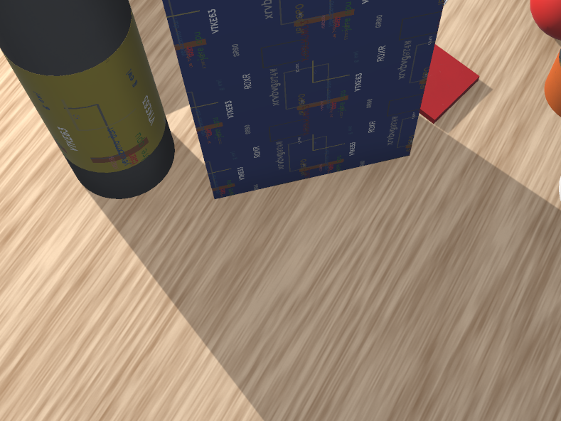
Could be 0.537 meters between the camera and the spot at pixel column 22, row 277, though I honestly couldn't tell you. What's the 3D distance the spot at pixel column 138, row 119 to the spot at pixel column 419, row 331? Looks like 0.231 meters.
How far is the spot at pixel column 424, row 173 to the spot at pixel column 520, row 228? About 0.079 meters, straight-line.
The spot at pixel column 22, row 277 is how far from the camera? About 0.54 meters.
